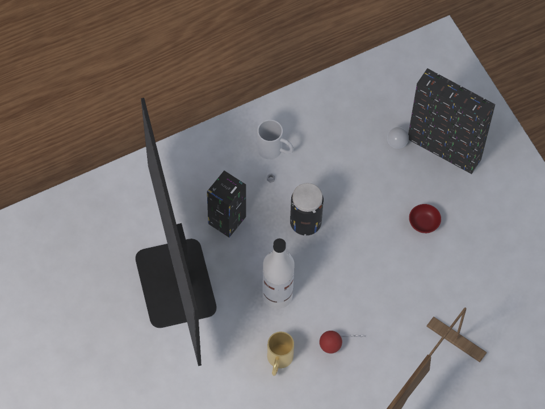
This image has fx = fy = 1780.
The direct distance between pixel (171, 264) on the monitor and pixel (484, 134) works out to 0.9 meters.
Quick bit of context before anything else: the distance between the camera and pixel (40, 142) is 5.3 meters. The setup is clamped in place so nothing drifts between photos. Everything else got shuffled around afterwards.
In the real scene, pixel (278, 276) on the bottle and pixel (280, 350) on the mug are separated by 0.2 meters, point to point.
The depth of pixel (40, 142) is 5.3 meters.
